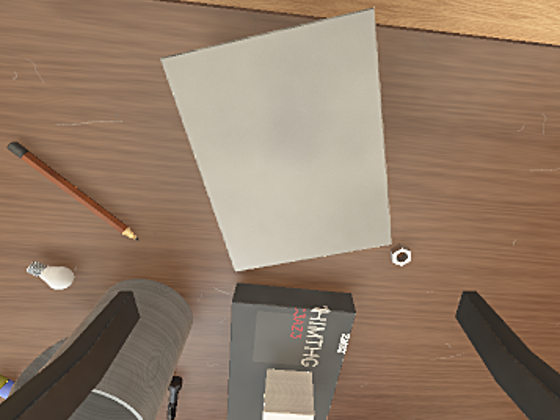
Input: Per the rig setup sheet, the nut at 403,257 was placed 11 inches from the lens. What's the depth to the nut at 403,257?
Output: 11 inches
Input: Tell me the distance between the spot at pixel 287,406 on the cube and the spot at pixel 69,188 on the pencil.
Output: about 10.2 inches
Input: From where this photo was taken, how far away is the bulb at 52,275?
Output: about 11.3 inches
